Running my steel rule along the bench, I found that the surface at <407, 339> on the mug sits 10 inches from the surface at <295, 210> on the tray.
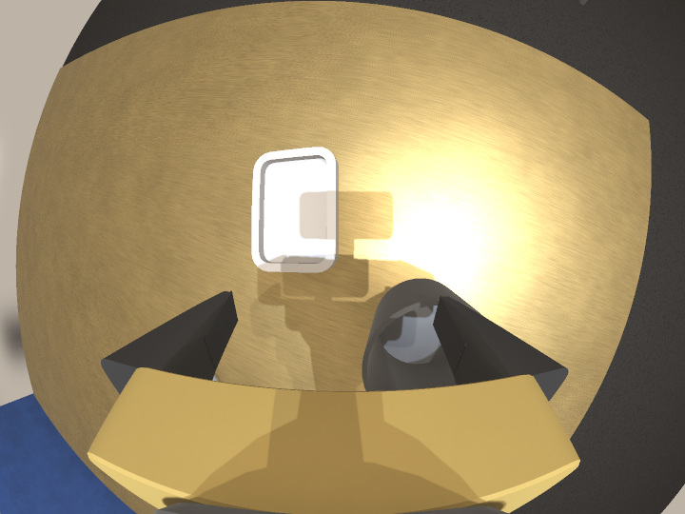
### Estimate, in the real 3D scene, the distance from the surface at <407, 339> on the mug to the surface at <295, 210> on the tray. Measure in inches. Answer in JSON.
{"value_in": 10}

